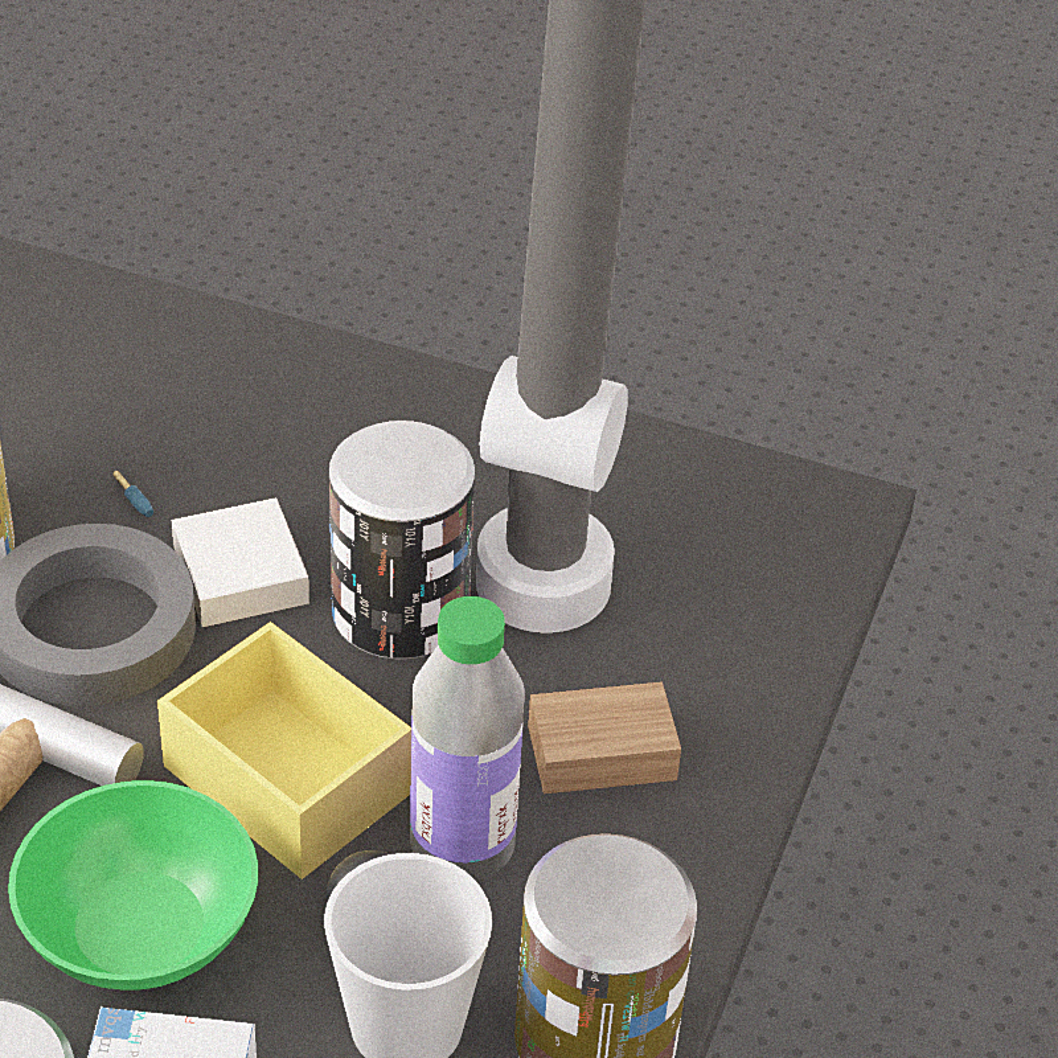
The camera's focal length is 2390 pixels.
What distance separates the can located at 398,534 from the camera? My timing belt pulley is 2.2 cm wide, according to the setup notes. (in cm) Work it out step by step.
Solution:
Real size ≈ 7.2 cm
Edges: (331, 539), (471, 539)
Size in the image = 471 - 331 = 140 px
Distance from the camera = focal length * real size / size in the image = 2390 * 7.2 / 140 = 122.9 cm
